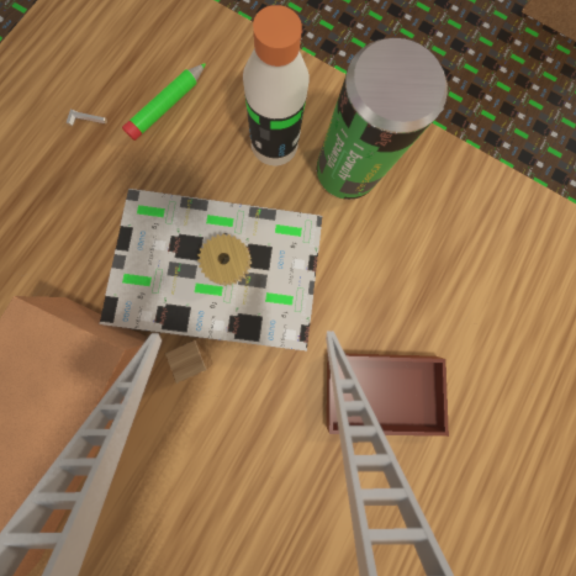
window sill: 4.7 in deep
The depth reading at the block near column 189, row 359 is 9.4 in.
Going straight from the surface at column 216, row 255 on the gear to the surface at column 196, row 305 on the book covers 2 in.
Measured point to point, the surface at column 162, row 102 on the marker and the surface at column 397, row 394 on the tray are 14.6 in apart.
